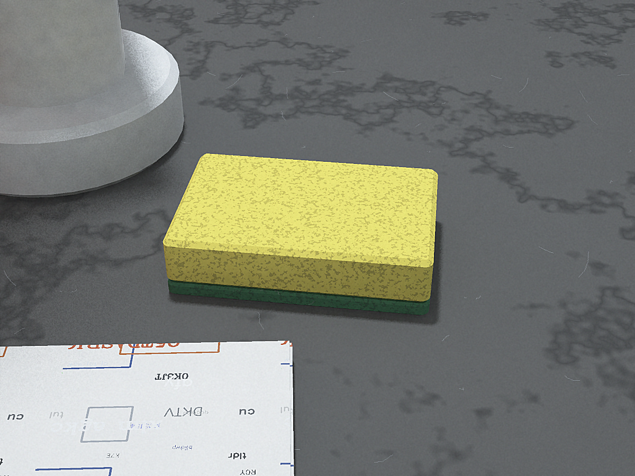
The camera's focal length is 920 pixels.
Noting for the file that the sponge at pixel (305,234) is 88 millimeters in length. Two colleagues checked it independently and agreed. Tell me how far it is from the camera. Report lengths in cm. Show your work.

Real size ≈ 8.8 cm (as stated)
Edge pixels: (172, 221), (434, 242)
Apparent size = √((434 - 172)² + (242 - 221)²) = 263 px
Depth = focal length × real size / apparent size = 920 × 8.8 / 263 = 30.8 cm
